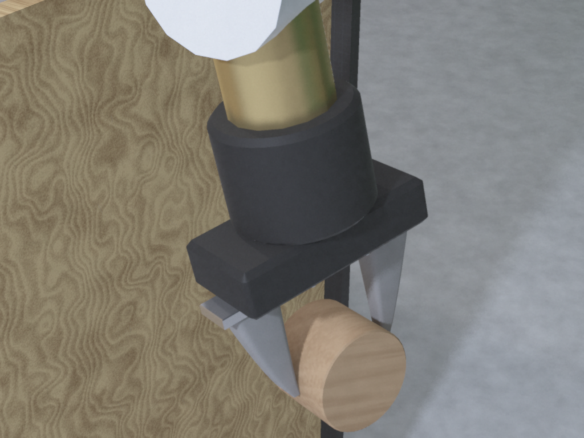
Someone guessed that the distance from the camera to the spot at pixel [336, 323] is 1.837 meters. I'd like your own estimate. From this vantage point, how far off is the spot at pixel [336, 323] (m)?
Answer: around 0.555 meters
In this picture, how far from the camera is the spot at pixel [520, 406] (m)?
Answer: around 1.792 meters
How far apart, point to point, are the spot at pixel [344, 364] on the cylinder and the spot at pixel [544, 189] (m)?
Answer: around 1.947 meters
